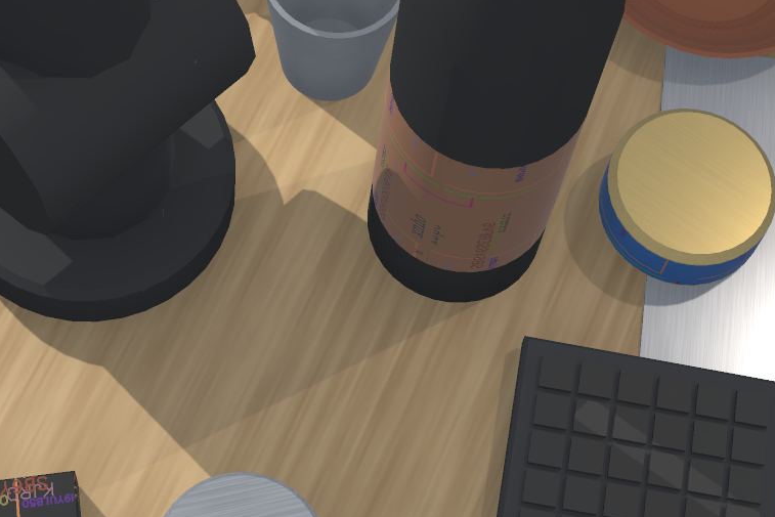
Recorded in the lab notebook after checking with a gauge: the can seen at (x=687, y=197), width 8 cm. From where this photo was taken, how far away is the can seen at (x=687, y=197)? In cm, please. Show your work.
Actual size: about 8.0 cm (from the question)
Edges: (611, 156), (762, 237)
Size in pixels = sqrt((762 - 611)^2 + (237 - 156)^2) = 171 px
Focal length: about 1940 px
Distance = focal length * actual size / size in pixels = 1940 * 8.0 / 171 = 90.8 cm
